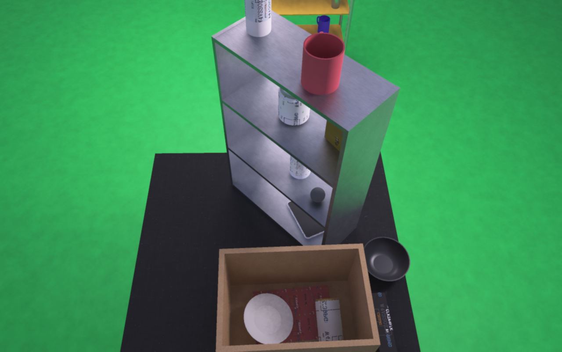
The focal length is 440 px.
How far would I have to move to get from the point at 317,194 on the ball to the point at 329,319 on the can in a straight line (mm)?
~334 millimeters
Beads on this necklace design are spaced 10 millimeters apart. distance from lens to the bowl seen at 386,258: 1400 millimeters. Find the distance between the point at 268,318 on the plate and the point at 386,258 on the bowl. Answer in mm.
~423 millimeters
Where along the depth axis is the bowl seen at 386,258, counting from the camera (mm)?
1400 millimeters
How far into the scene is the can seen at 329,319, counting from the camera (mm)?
~1188 millimeters
